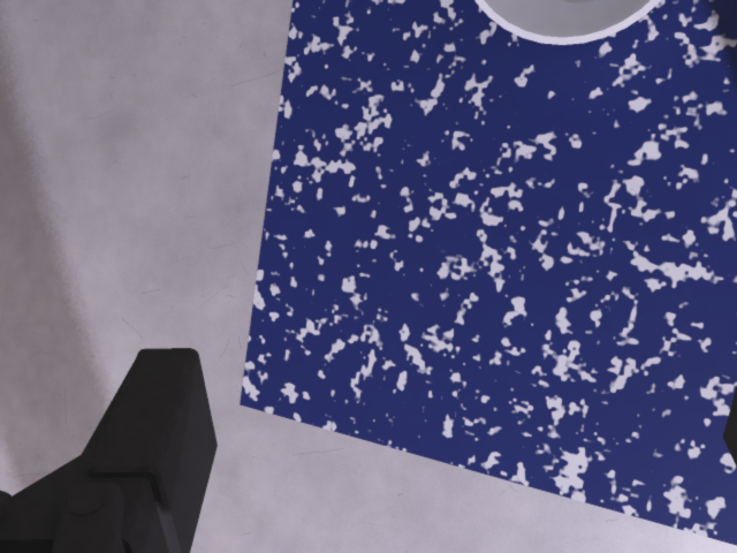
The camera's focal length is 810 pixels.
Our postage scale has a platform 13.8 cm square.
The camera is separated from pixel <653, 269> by 35.6 cm.
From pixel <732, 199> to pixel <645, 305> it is 5.9 cm.
